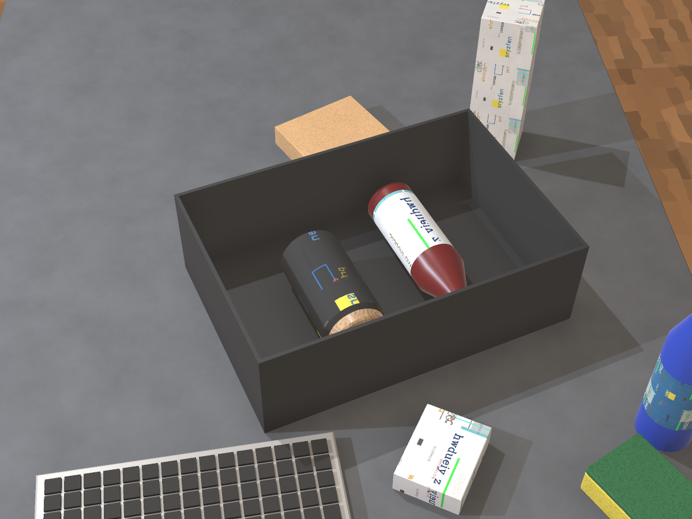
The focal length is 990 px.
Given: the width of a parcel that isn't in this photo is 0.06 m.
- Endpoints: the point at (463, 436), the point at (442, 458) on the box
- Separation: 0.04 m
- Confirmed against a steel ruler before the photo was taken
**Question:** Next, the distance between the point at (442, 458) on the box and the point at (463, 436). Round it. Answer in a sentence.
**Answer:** The point at (442, 458) on the box and the point at (463, 436) are 0.04 m apart.

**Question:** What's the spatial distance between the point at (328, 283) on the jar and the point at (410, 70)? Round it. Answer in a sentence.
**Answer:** Measured point to point, the point at (328, 283) on the jar and the point at (410, 70) are 0.58 m apart.

